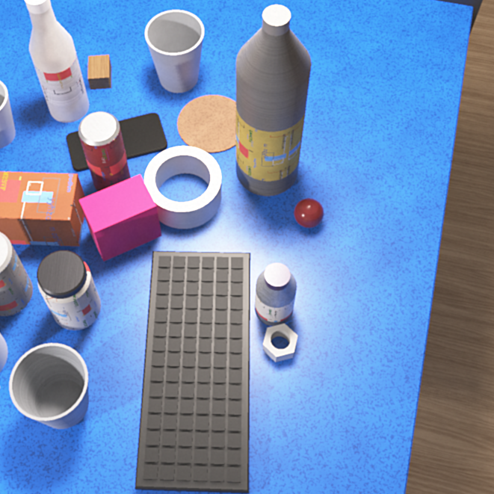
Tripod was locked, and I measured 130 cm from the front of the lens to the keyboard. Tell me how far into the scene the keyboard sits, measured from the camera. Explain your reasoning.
Distance = 130.0 cm (your figure)
Answer: 130.0 cm
